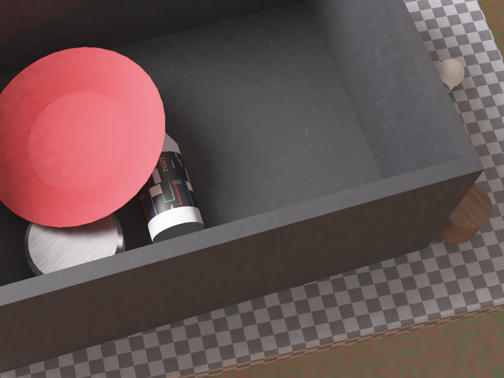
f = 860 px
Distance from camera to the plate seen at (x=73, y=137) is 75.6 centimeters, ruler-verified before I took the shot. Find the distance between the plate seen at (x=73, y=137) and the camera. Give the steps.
Distance ≈ 75.6 cm, as given
No estimate is needed, so the answer is 75.6 cm.
